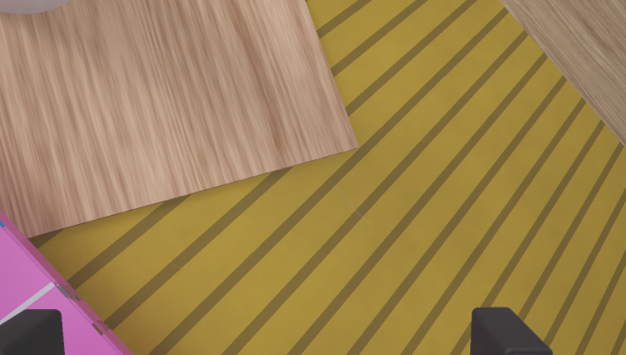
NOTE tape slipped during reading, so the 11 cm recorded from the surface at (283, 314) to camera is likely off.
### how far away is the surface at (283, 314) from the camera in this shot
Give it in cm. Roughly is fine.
20 cm

